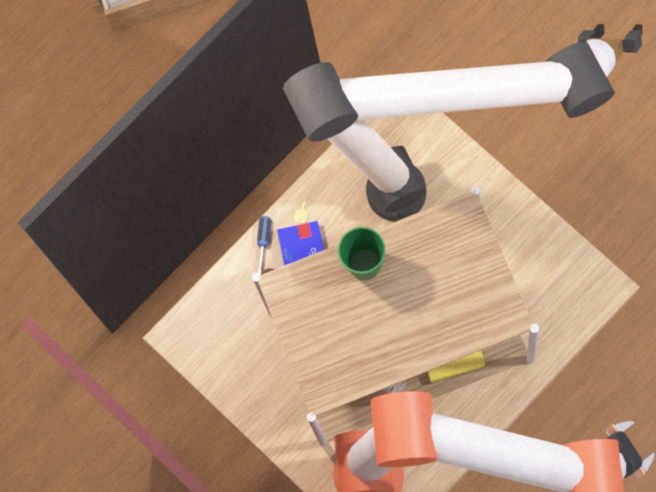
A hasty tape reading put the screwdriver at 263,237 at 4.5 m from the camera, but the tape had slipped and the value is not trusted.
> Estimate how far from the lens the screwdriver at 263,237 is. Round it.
about 4 m
